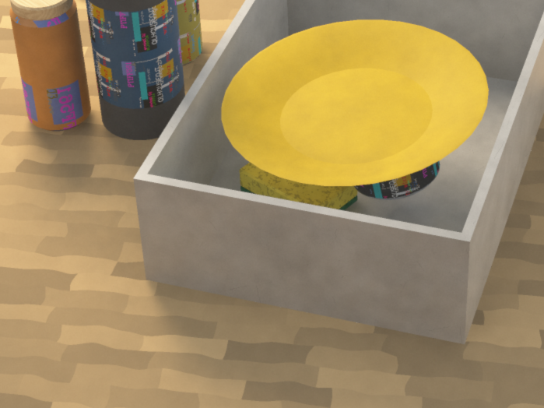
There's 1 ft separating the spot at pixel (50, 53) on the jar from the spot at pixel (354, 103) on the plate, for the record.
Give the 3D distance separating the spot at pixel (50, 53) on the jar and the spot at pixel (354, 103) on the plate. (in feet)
I get 1 ft.

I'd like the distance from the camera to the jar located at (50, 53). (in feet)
The depth is 5.2 ft.

